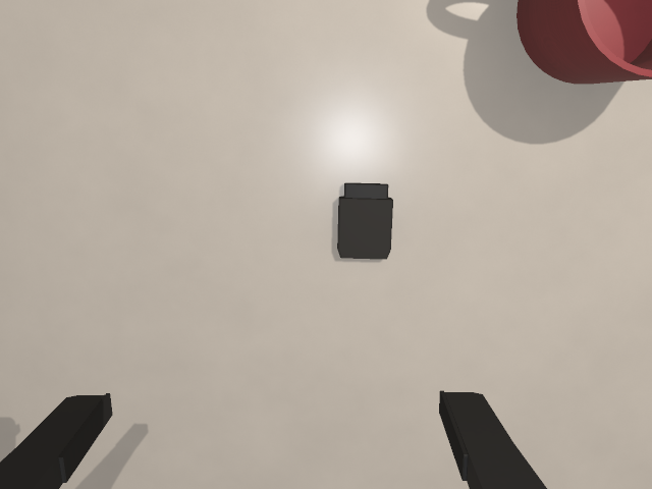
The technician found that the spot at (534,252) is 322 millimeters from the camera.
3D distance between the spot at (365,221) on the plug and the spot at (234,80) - 101 millimeters
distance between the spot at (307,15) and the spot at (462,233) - 142 millimeters
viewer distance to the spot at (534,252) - 322 millimeters
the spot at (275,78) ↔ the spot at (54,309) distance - 186 millimeters
